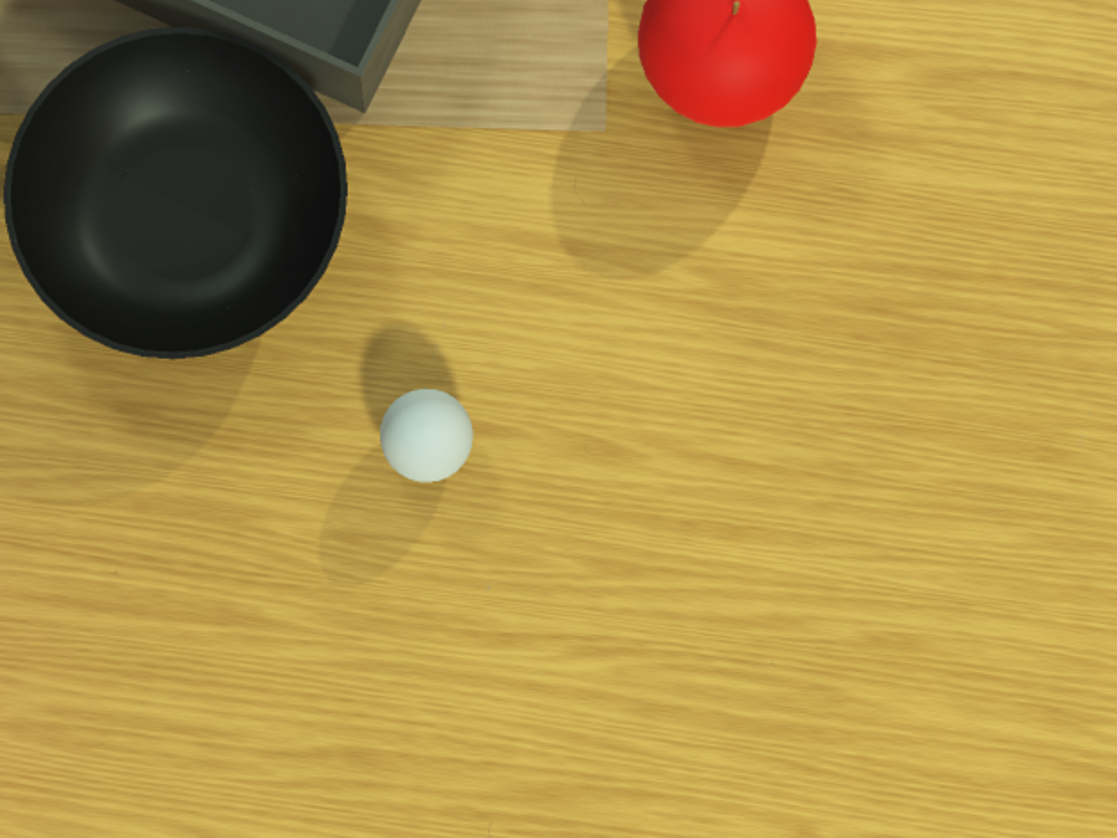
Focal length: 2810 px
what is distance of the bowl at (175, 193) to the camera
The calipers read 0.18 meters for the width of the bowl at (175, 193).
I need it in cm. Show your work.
Physical size ≈ 18.0 cm (given)
Endpoints: (4, 192), (346, 192)
Size in pixels = 346 − 4 = 342 px
Distance from the camera = focal length × physical size / size in pixels = 2810 × 18.0 / 342 = 147.9 cm
